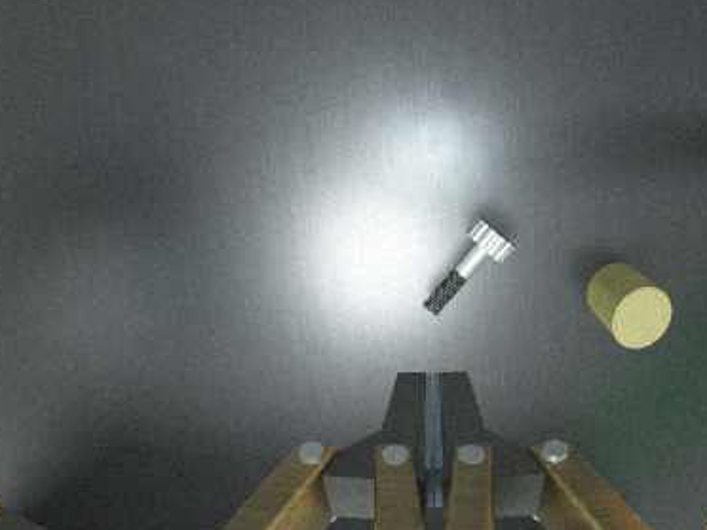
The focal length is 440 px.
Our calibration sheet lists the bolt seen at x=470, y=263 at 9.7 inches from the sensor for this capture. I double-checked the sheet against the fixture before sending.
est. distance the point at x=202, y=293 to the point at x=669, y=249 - 13 inches
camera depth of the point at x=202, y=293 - 12.2 inches
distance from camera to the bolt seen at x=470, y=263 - 9.7 inches
